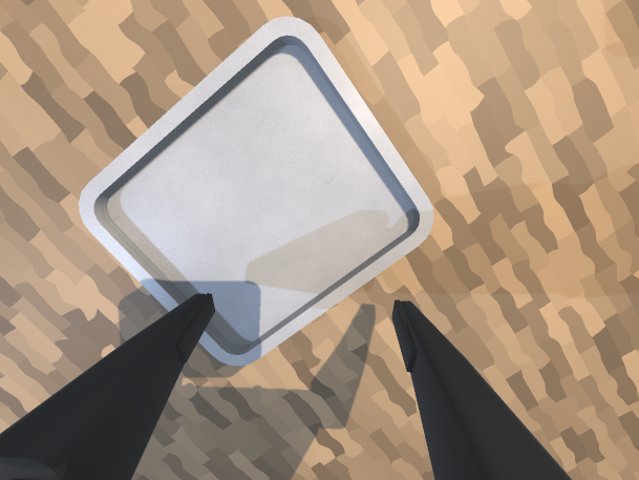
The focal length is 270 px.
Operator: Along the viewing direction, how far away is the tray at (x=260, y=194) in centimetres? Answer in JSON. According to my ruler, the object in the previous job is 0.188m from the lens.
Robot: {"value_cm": 12.6}
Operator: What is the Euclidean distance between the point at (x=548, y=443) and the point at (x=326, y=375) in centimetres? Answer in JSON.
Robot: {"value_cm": 14.7}
